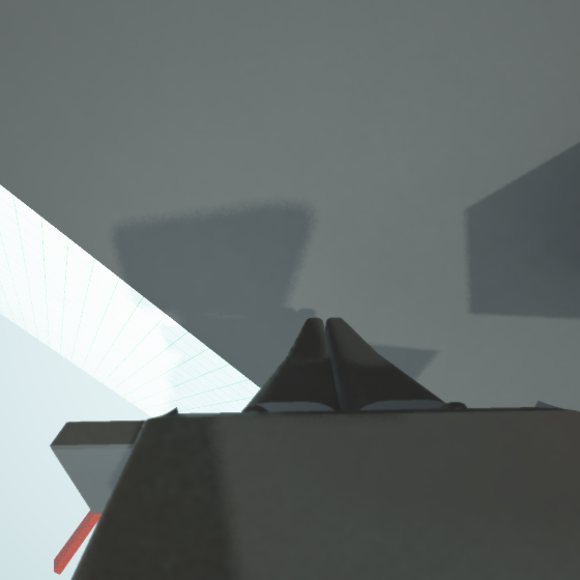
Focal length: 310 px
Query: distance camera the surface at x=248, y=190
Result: 10 cm.
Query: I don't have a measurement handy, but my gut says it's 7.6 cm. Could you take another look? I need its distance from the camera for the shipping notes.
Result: 10 cm.
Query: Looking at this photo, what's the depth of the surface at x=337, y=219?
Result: 9.3 cm.
